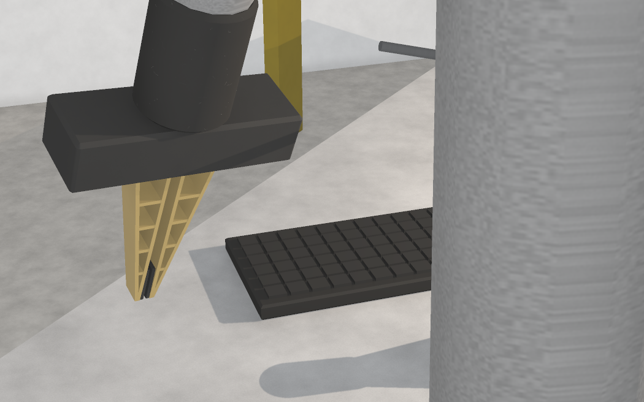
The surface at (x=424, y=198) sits 1.065 meters from the camera.
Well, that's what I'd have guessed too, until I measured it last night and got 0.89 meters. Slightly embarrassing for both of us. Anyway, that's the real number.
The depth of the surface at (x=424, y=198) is 0.89 meters.
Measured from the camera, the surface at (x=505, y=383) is 0.176 meters away.
